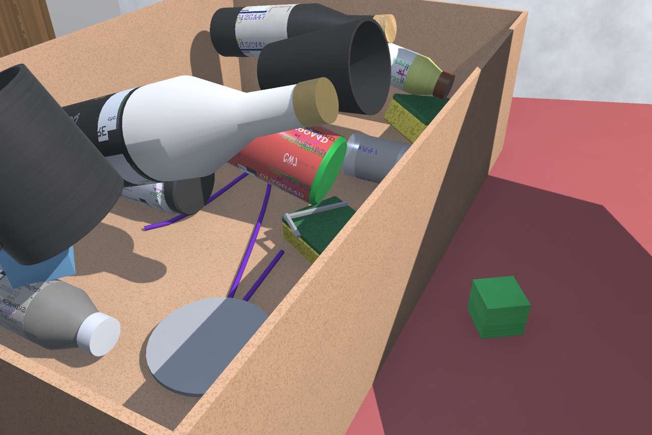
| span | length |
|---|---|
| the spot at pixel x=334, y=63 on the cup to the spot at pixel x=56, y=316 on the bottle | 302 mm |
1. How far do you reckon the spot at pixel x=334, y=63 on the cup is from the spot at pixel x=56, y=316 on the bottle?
Using the given value, 302 mm.
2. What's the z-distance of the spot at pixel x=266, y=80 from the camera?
That's 551 mm.
